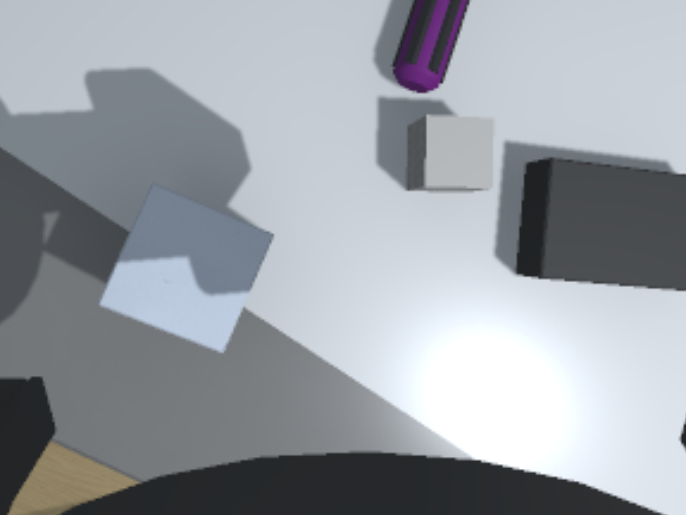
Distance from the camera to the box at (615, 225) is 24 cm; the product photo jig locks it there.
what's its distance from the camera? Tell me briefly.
24 cm.
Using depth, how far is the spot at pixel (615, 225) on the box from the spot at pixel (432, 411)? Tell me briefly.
Straight line: 10 cm.
